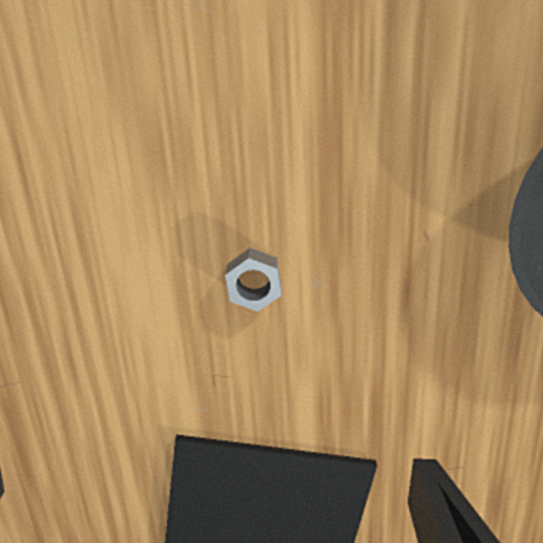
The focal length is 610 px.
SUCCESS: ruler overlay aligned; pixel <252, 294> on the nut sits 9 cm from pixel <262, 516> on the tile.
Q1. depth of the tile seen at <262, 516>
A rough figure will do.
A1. It's 22 cm away.

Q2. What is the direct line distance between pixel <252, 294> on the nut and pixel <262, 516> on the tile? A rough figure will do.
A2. Straight line: 9 cm.

